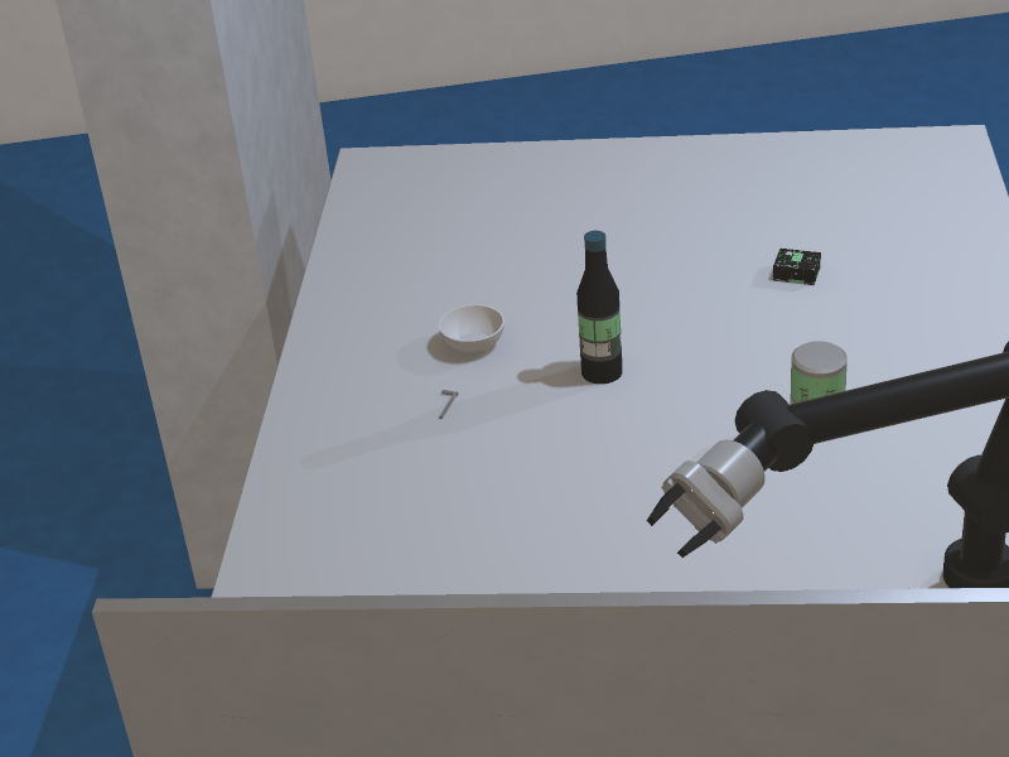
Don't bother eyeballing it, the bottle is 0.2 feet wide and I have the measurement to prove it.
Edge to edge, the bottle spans 0.2 feet.
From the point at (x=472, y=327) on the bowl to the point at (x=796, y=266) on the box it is 1.8 feet.
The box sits 9.5 feet from the camera.
